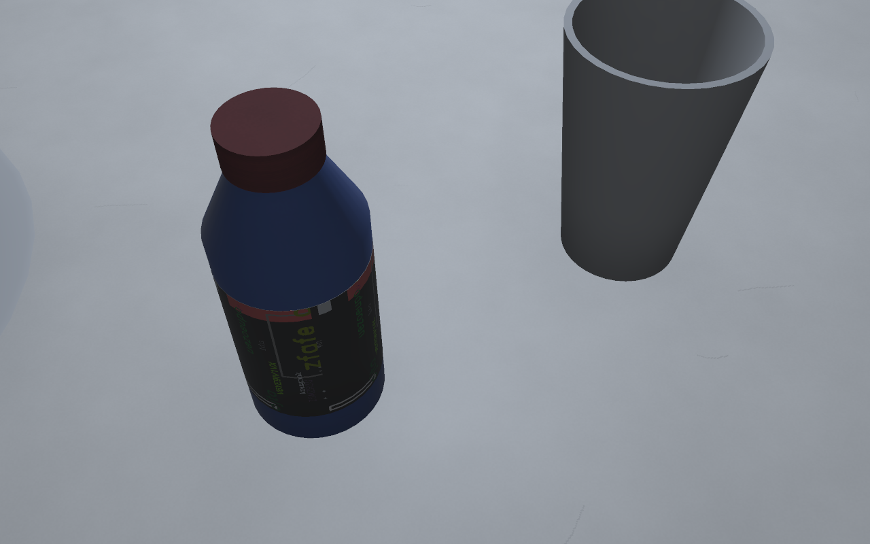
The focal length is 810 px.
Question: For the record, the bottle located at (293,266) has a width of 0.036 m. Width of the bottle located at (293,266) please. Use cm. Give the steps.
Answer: Real span ≈ 3.6 cm (from the question)
There's nothing to calculate: the width is 3.6 cm.
